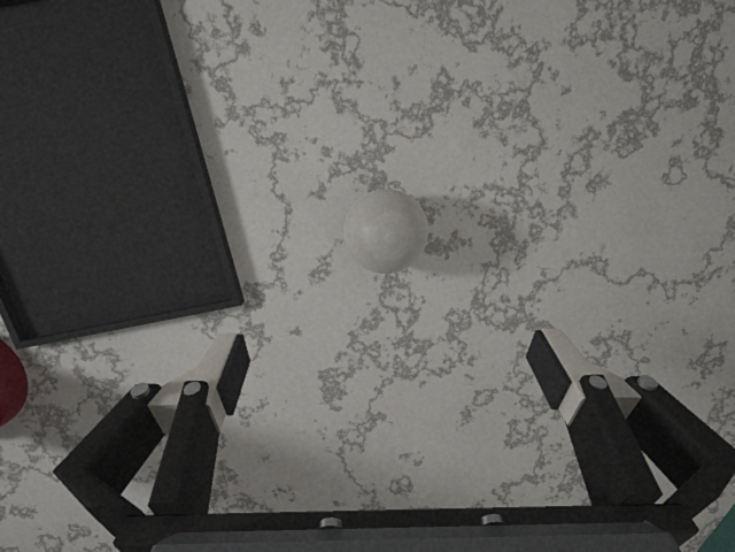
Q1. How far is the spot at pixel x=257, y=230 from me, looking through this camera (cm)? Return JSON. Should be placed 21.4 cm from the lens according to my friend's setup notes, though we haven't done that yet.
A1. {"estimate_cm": 25.8}

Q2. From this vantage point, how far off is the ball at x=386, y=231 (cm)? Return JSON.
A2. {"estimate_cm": 20.8}

